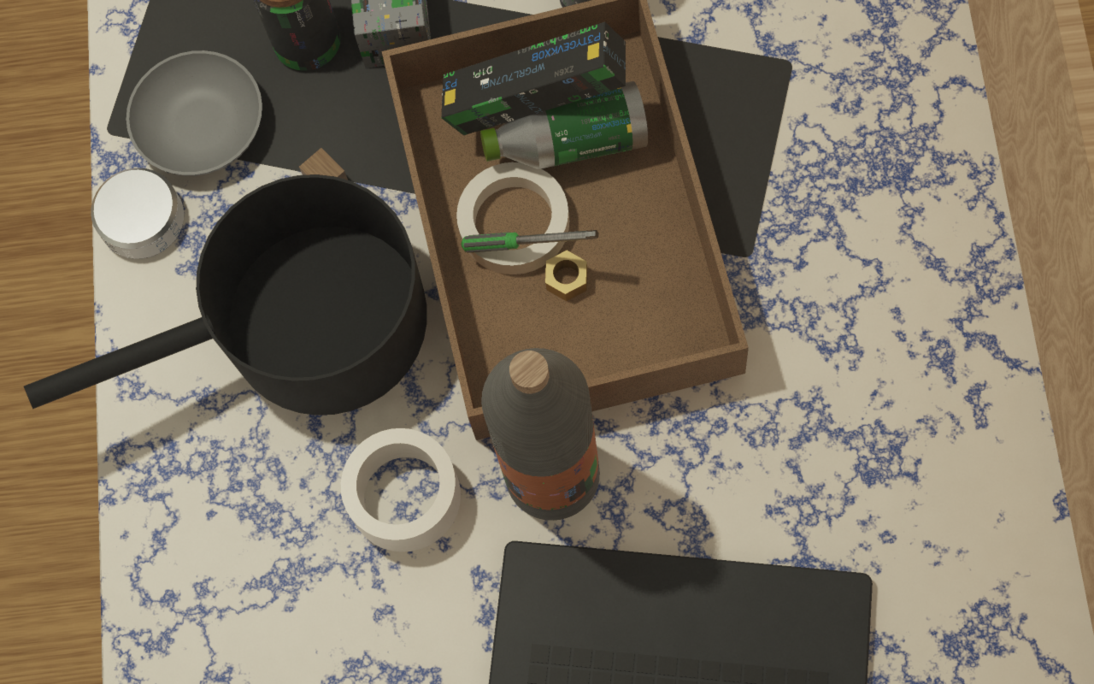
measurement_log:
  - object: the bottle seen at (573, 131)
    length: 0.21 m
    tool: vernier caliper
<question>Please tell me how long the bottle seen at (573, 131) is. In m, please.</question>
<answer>0.21 m</answer>
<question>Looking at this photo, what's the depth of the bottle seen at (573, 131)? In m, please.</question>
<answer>About 2.39 m</answer>
